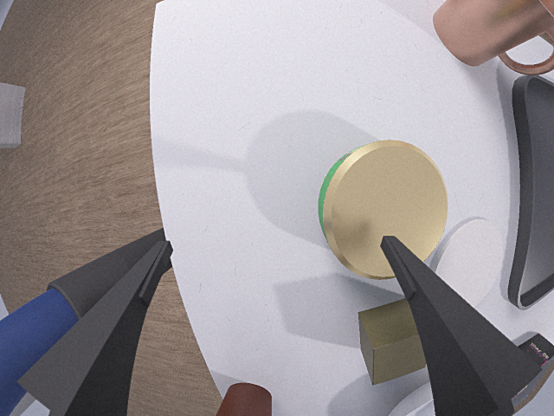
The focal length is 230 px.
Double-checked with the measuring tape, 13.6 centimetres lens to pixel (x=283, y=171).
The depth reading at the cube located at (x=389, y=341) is 10.7 centimetres.
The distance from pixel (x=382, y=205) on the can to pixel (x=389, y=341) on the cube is 8.3 centimetres.
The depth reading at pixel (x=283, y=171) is 13.6 centimetres.
